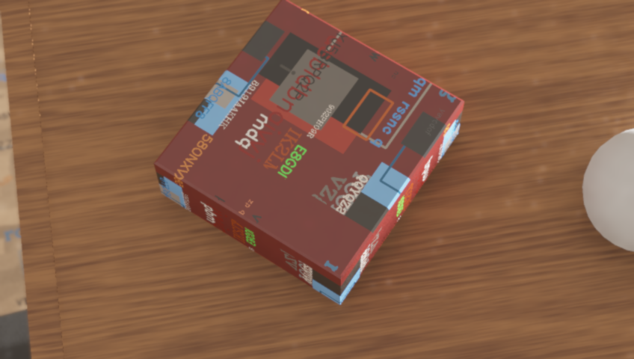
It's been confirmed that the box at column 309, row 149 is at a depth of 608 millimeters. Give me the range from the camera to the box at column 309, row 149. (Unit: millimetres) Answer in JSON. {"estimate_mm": 608}
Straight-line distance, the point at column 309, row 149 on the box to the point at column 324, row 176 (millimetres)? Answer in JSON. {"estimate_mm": 15}
